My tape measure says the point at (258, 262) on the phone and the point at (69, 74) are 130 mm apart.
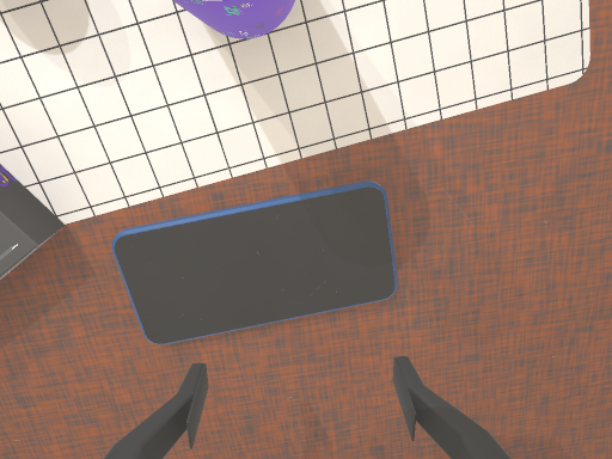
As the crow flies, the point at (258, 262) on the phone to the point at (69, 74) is 130 mm.
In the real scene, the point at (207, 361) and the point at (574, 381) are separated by 245 mm, point to point.
